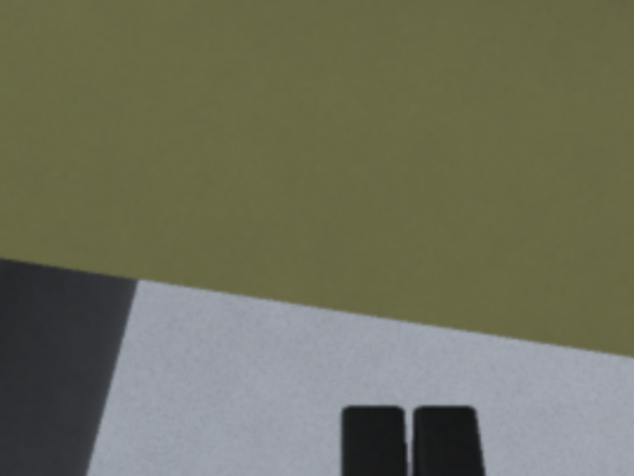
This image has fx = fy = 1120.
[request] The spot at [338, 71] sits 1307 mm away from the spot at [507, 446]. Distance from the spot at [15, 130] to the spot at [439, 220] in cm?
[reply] 14.1 cm
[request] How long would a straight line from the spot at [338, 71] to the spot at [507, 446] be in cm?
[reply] 130.7 cm
